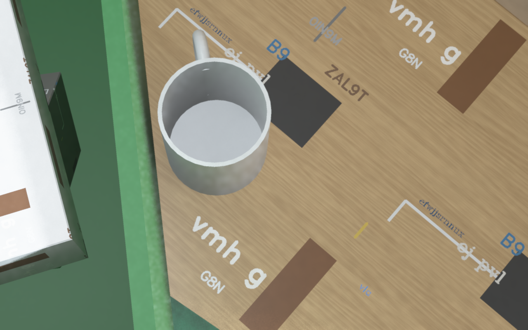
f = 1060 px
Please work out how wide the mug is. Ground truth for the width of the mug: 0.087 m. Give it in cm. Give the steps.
Real size ≈ 8.7 cm (your figure)
There's nothing to calculate: the width is 8.7 cm.
